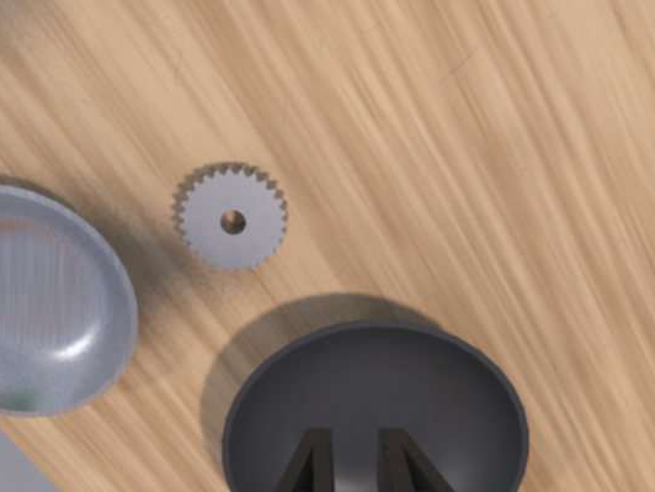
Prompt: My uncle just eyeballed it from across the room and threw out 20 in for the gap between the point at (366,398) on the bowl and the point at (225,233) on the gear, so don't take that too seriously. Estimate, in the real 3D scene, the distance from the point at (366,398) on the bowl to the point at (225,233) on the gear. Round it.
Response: Approx. 4 in

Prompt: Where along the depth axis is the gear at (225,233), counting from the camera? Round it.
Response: Approx. 9 in

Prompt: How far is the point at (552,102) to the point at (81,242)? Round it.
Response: Approx. 7 in

